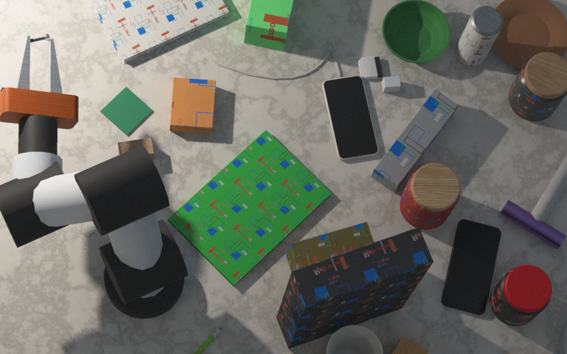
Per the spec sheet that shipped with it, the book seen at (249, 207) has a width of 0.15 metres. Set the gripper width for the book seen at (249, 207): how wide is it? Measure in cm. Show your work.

Actual span = 15.0 cm (as stated)
So the width is 15.0 cm.
